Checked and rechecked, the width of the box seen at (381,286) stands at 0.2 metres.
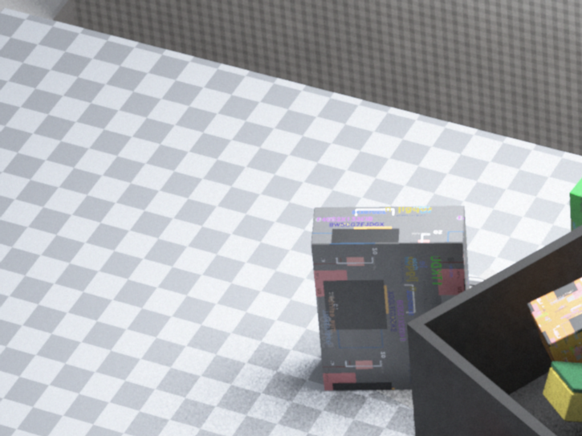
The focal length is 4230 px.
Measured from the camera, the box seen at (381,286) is 6.22 metres away.
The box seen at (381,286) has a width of 0.2 metres.
